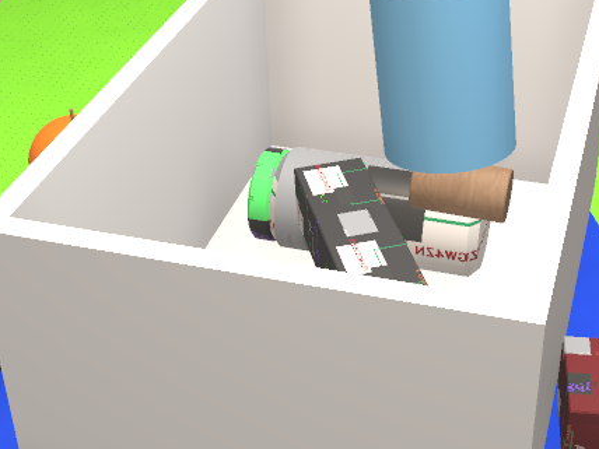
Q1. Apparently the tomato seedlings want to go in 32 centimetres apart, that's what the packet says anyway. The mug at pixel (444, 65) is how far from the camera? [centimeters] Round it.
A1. Around 66 centimetres.

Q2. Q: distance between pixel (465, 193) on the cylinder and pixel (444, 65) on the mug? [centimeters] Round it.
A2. Roughly 8 centimetres.

